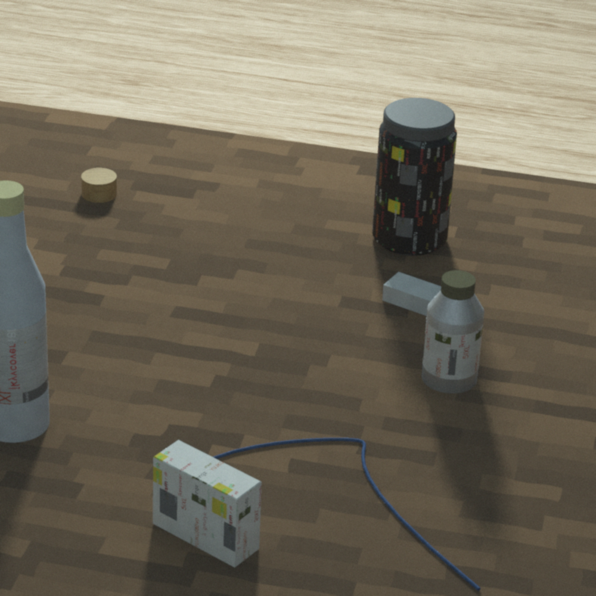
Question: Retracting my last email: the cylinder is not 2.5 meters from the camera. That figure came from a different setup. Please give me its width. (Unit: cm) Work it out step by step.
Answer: Depth ≈ 206.8 cm
Edges: (81, 185), (116, 185)
Apparent size = 116 - 81 = 35 px
Focal length ≈ 1990 px
Actual size = depth · apparent size / focal length = 206.8 · 35 / 1990 = 3.6 cm
